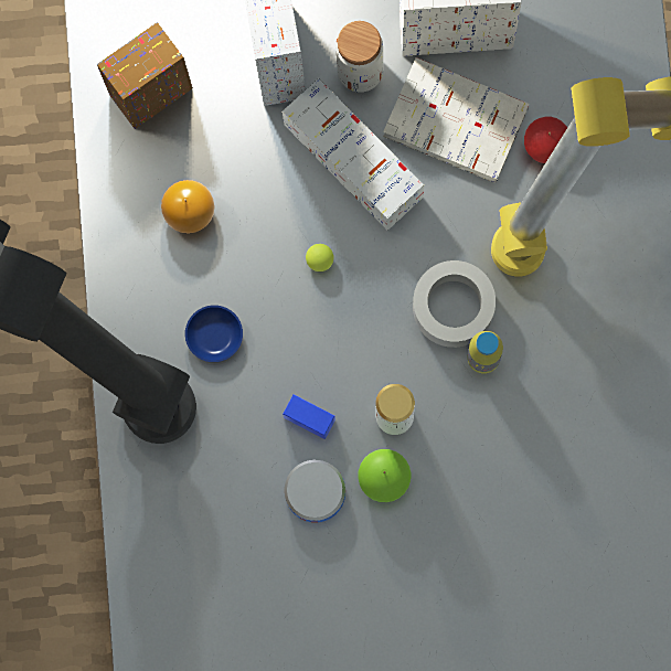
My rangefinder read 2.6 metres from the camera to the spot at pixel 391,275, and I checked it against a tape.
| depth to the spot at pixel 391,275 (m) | 2.6 |
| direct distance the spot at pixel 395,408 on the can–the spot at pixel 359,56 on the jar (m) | 0.4 |
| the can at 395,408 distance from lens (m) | 2.5 |
